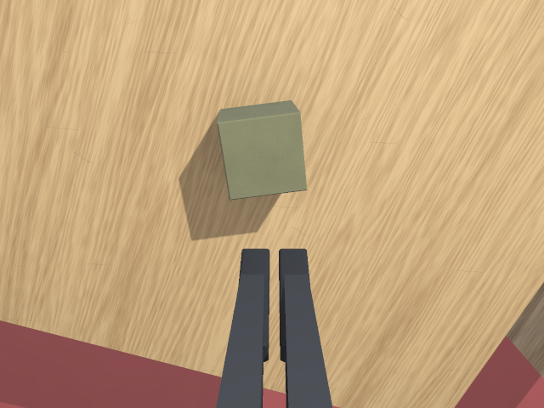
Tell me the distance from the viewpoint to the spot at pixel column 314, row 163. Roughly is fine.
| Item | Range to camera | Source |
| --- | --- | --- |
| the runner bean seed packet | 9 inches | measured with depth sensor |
11 inches
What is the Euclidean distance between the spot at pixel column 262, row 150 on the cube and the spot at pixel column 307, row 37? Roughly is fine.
3 inches
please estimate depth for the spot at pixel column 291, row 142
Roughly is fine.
9 inches
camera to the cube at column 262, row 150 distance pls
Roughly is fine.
9 inches
